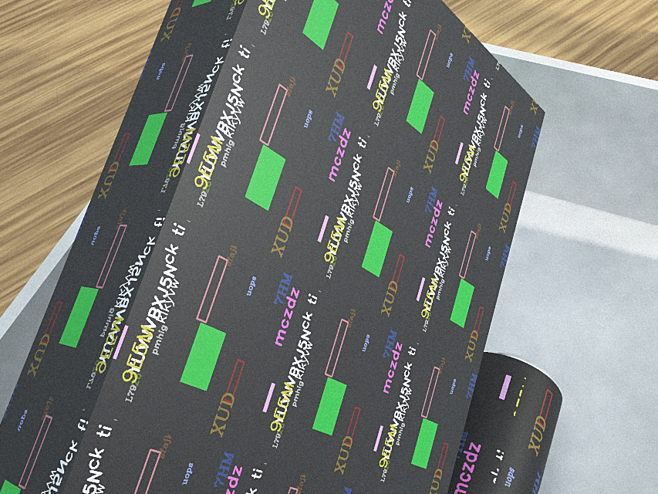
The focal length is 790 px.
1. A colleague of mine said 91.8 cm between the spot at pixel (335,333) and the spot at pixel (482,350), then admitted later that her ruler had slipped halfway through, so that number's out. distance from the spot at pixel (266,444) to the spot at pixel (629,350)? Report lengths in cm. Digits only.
31.1
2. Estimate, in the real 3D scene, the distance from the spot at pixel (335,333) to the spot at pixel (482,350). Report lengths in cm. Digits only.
10.3
